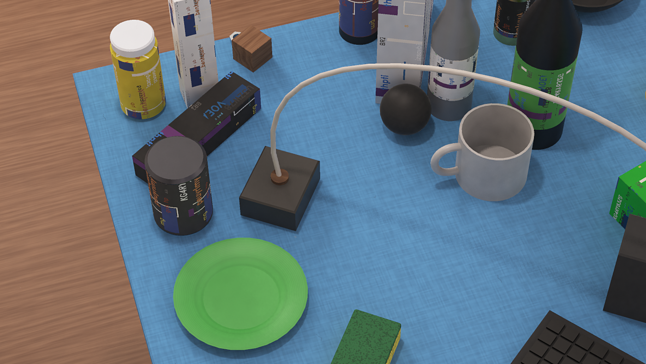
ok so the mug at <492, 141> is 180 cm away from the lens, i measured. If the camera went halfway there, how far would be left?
90 cm
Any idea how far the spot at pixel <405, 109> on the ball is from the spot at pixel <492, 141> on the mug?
about 12 cm
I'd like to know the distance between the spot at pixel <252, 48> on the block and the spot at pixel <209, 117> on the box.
about 14 cm
